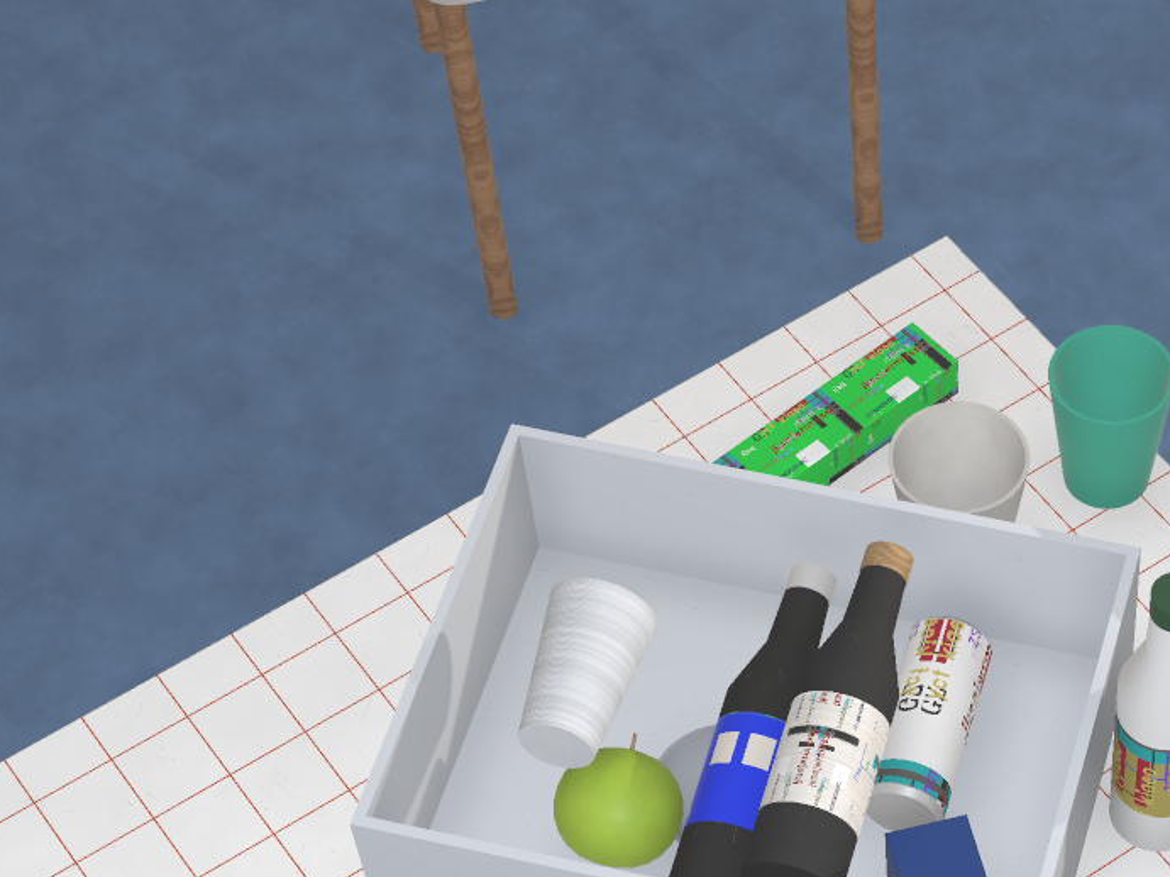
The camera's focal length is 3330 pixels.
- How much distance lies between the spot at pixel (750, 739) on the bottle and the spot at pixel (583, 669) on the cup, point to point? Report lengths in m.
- 0.11 metres
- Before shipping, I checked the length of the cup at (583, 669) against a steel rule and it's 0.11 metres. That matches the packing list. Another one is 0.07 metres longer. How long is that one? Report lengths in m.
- 0.18 metres
